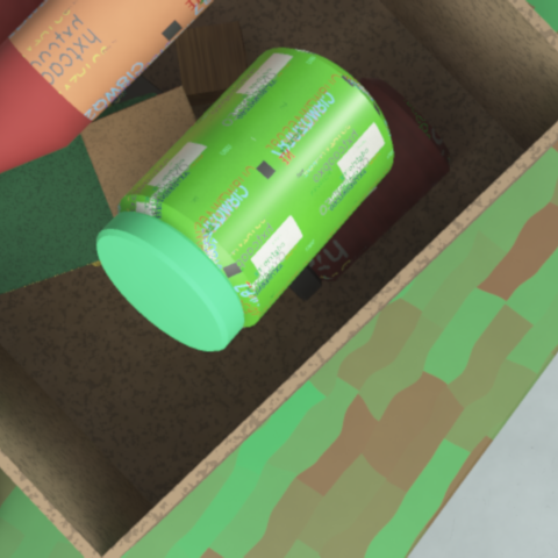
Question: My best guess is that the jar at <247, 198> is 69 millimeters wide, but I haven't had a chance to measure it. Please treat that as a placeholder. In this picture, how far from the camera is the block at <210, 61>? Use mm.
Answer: 860 millimeters

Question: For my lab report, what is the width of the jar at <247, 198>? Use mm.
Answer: 77 millimeters

